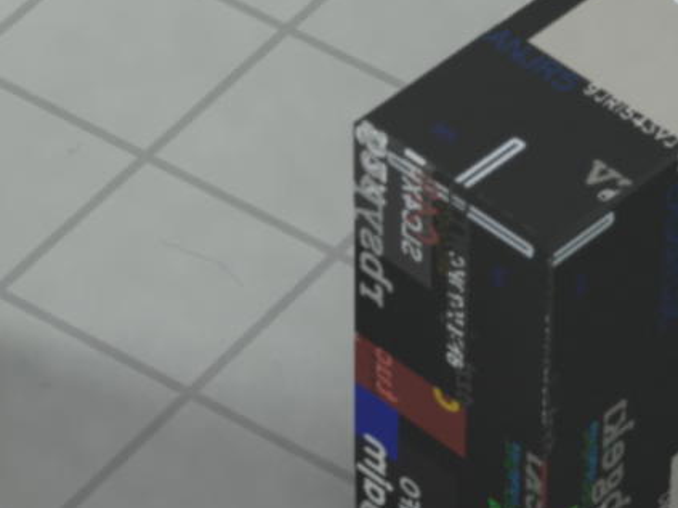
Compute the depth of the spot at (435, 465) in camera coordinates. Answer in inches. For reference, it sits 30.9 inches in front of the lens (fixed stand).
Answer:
30.9 inches
